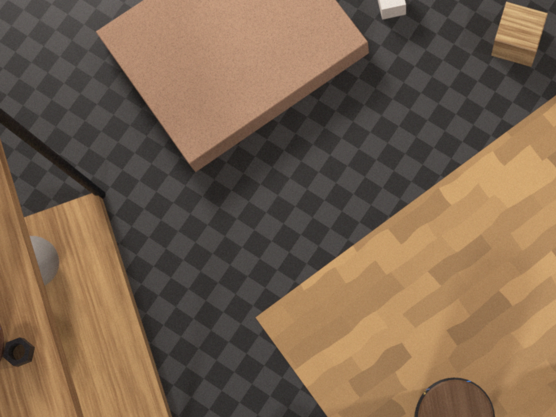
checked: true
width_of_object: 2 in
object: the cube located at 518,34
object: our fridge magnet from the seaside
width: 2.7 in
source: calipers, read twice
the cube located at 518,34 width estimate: 2 in.
